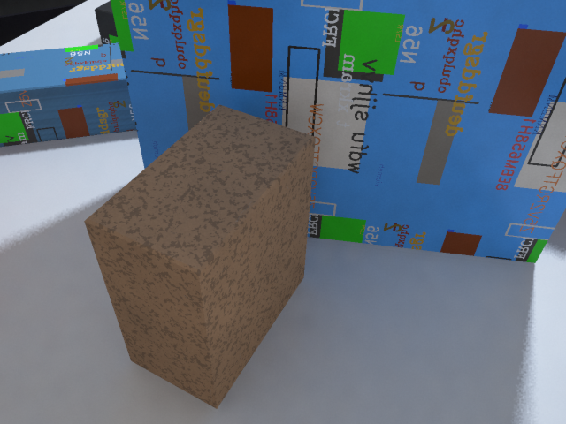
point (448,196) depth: 0.233 metres.
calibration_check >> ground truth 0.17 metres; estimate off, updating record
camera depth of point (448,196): 0.17 metres.
